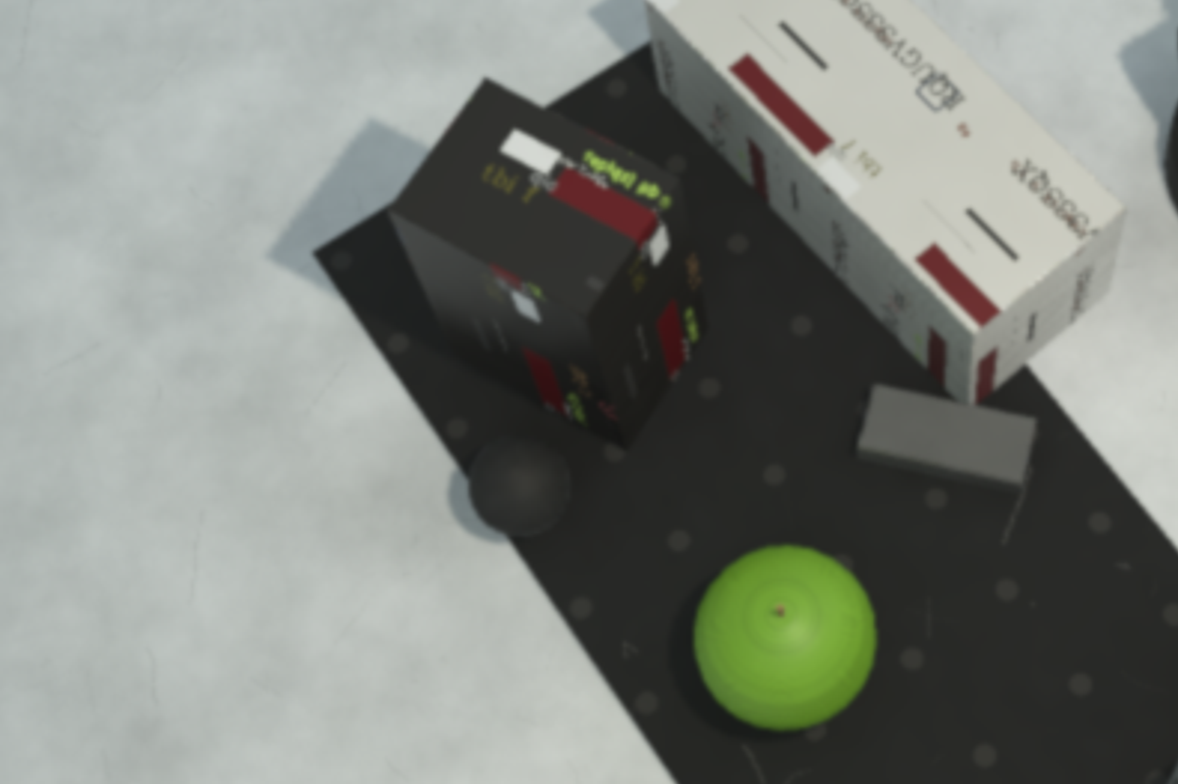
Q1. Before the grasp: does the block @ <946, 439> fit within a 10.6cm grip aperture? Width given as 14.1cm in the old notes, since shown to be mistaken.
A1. yes

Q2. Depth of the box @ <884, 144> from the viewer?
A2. 96.2cm

